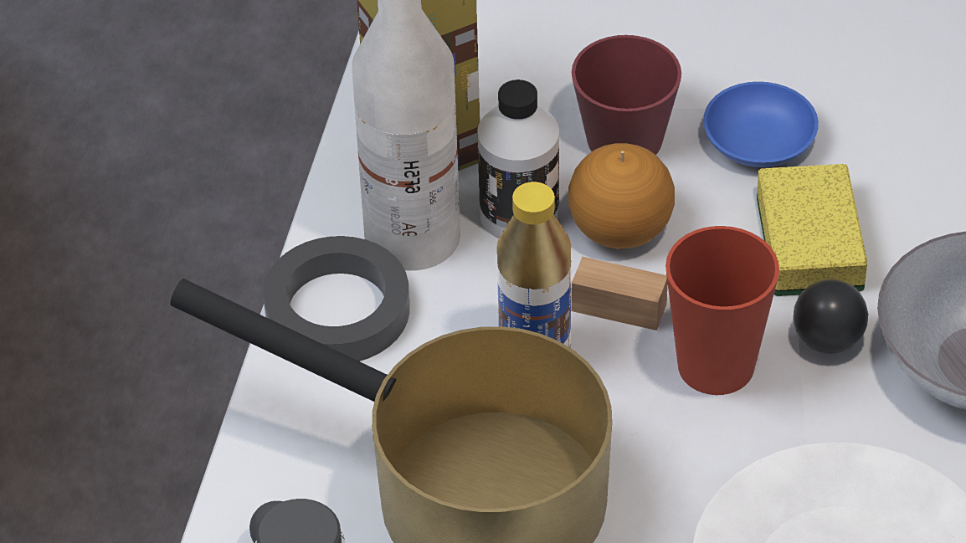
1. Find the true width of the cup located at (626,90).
For the cup located at (626,90), the width is 8 centimetres.
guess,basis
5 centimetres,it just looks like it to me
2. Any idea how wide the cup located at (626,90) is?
For the cup located at (626,90), the width is 8 centimetres.
